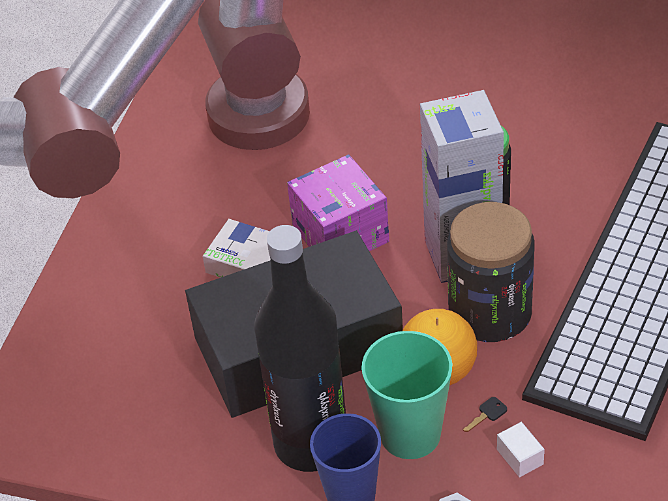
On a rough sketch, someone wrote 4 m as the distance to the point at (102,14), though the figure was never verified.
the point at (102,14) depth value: 3.04 m.
